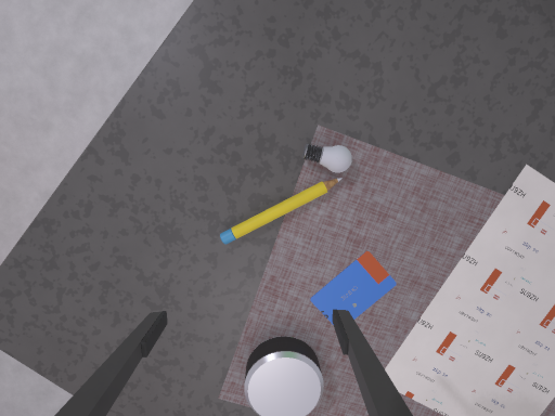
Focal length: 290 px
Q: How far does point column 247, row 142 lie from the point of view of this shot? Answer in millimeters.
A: 295 millimeters
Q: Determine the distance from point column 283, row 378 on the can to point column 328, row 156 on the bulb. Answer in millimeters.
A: 233 millimeters
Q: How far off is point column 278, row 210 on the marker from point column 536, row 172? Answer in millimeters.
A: 283 millimeters
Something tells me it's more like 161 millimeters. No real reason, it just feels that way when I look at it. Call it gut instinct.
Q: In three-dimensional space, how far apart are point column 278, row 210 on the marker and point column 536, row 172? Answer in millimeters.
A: 283 millimeters
